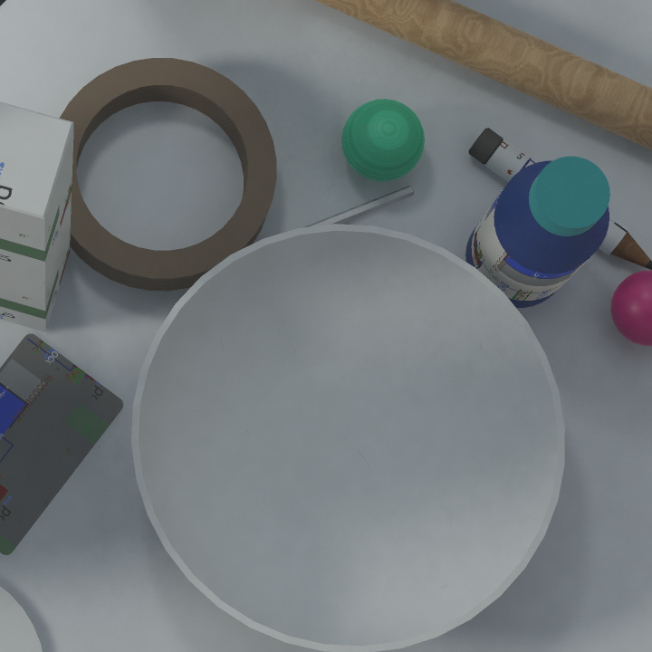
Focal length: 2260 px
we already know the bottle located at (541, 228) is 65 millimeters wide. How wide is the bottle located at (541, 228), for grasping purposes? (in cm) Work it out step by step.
True span = 6.5 cm, as given
So the width is 6.5 cm.
